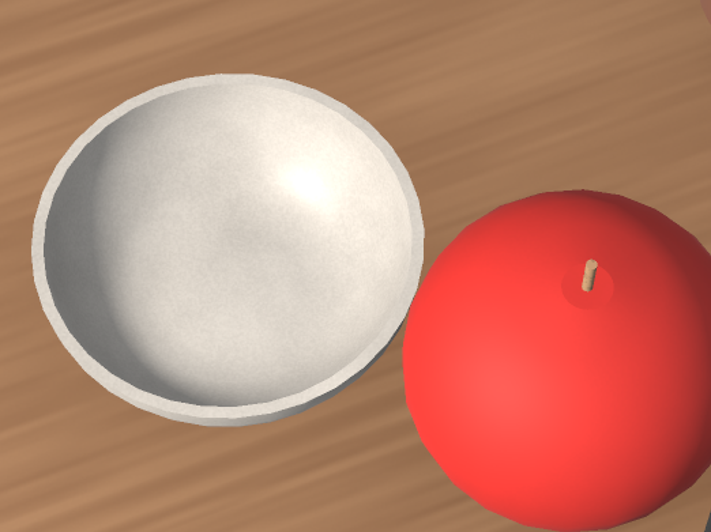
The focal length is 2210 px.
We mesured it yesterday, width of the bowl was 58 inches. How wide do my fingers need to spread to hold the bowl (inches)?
Roughly 3.8 inches. The 58 inches figure must have the wrong number or unit.
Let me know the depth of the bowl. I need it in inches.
22.7 inches.
